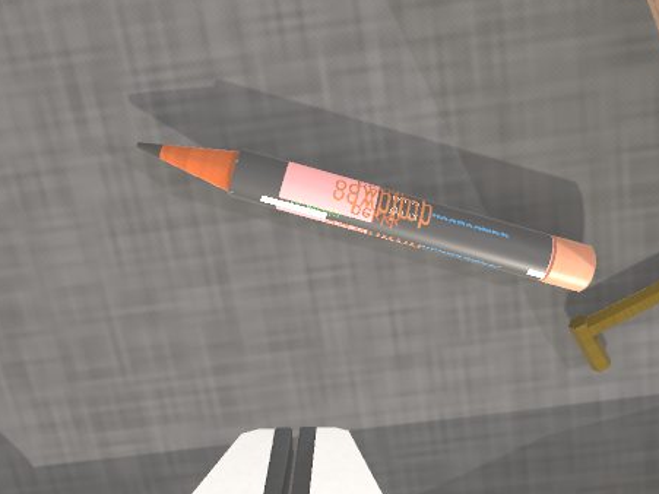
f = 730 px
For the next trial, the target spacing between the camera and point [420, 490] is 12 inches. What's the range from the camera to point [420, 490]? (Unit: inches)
10.5 inches or so.
